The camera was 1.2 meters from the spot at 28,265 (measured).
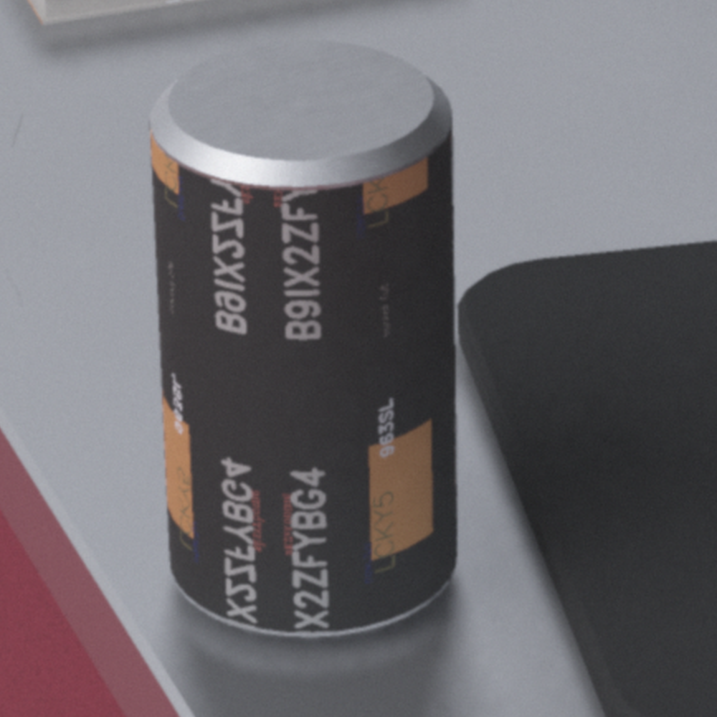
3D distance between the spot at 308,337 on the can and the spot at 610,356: 0.144 meters
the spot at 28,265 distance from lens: 1.2 meters
